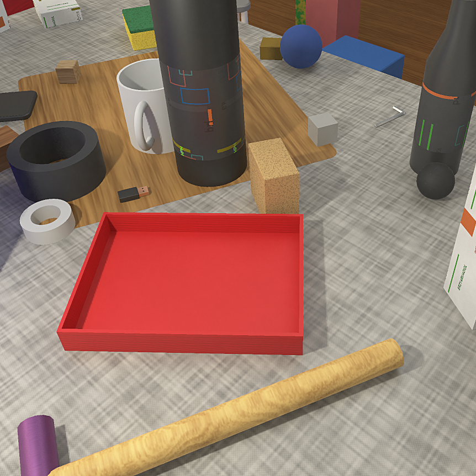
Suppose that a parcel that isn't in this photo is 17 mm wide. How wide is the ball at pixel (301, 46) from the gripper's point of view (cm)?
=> about 6.4 cm
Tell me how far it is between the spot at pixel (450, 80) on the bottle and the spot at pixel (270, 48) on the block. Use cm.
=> about 38.9 cm
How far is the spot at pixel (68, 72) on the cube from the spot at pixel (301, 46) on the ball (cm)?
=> about 35.8 cm
